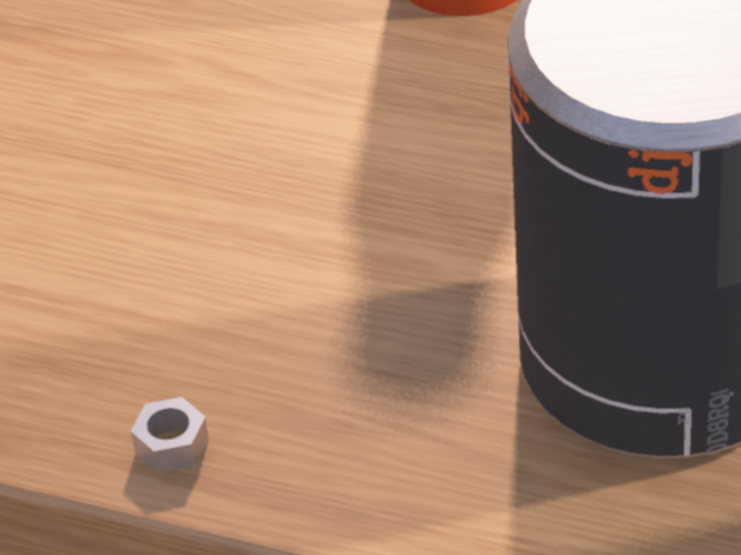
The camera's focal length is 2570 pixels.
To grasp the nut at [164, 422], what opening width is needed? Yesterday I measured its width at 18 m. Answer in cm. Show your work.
18 m can't be right, so I'll go by the picture.
Distance ~ 63.1 cm
Edges: (134, 441), (207, 427)
Size in pixels = sqrt((207 - 134)**2 + (441 - 427)**2) = 74 px
Physical size = distance * size in pixels / focal length = 63.1 * 74 / 2570 = 1.8 cm
